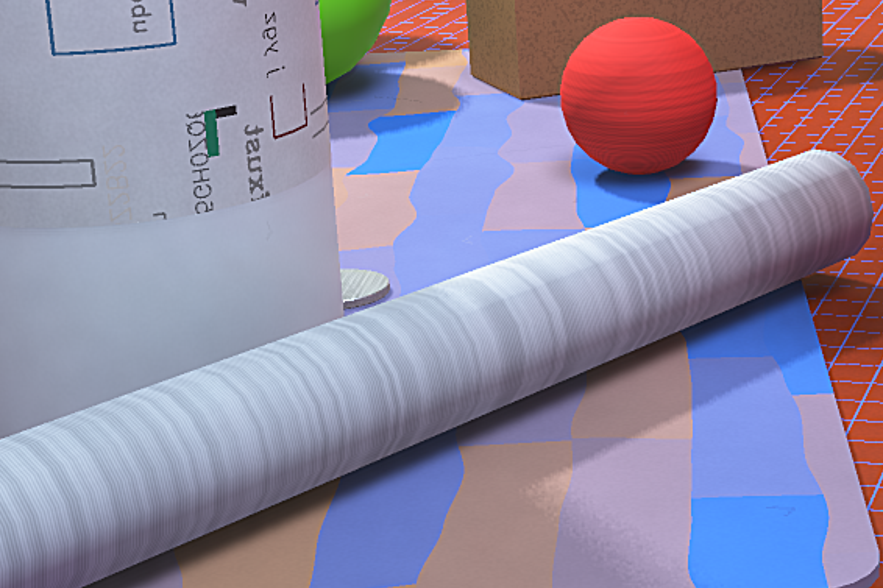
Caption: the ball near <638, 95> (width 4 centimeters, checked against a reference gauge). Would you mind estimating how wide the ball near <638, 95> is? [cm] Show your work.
Physical size = 4.0 cm (as stated)
No estimate is needed, so the answer is 4.0 cm.
